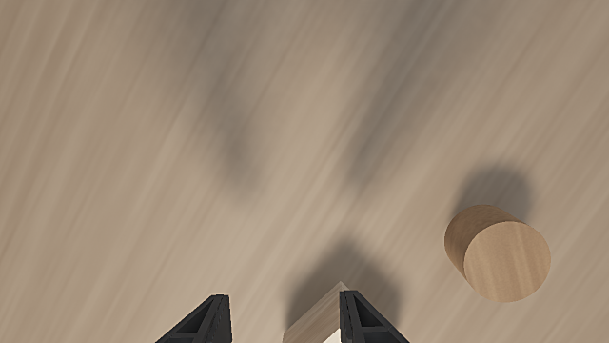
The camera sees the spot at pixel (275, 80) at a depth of 186 millimetres.
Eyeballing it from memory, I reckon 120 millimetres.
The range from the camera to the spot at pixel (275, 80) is 186 millimetres.
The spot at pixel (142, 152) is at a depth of 194 millimetres.
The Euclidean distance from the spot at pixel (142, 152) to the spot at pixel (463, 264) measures 148 millimetres.
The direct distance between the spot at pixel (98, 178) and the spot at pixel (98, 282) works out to 52 millimetres.
